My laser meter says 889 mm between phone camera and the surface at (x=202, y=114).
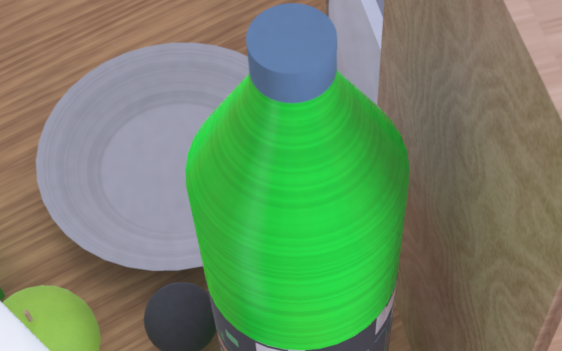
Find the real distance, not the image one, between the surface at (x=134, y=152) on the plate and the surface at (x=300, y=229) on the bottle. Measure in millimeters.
416 millimeters
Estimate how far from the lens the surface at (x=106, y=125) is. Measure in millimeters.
881 millimeters
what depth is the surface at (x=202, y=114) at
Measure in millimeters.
889 millimeters
